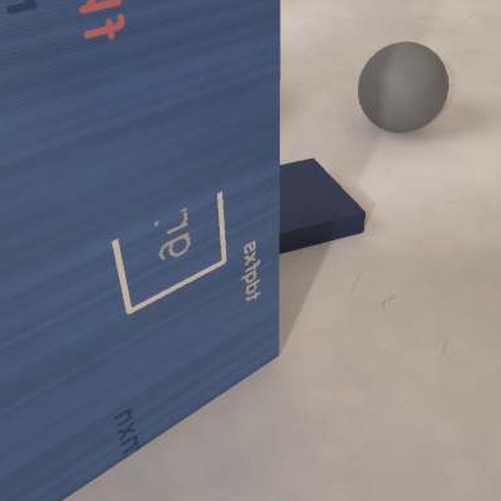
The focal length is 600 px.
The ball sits 0.269 meters from the camera.
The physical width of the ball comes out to 0.041 meters.
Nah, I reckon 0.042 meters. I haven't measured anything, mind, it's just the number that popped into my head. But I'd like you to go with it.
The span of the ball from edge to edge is 0.041 meters.
